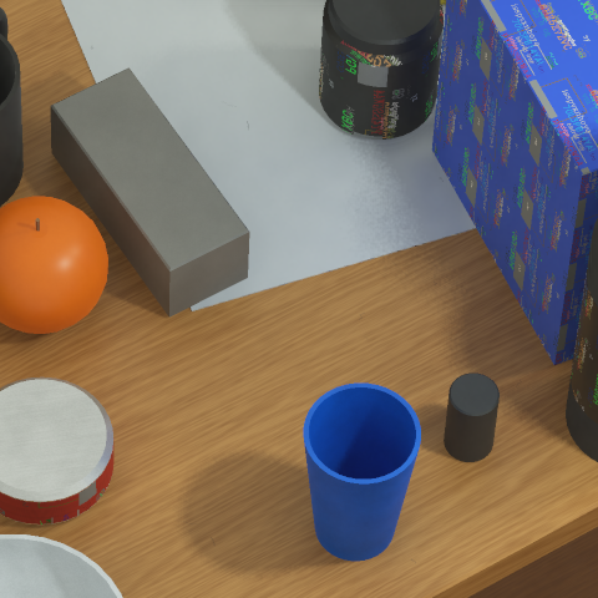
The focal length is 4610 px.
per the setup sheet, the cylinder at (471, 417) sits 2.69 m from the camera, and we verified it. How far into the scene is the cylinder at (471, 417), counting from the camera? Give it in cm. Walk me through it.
Depth = 269.0 cm, as given
Answer: 269.0 cm
